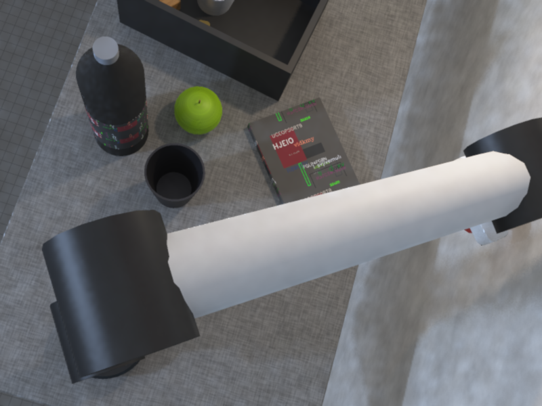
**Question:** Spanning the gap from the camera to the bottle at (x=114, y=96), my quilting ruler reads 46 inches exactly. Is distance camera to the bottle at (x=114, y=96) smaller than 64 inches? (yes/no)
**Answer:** yes

